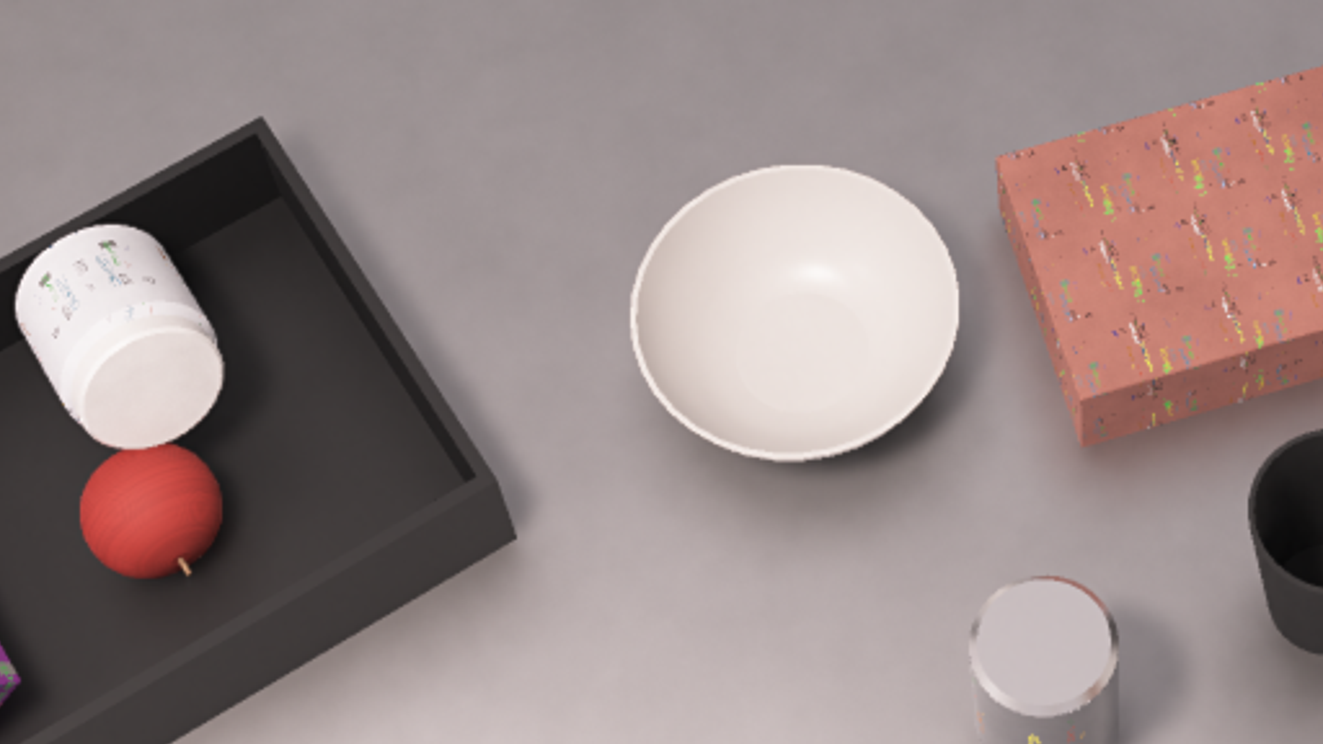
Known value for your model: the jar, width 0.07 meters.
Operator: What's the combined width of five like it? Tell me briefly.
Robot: That comes to 0.35 meters.
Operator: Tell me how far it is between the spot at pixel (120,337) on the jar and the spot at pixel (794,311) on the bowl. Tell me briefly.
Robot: It comes to 0.32 meters.
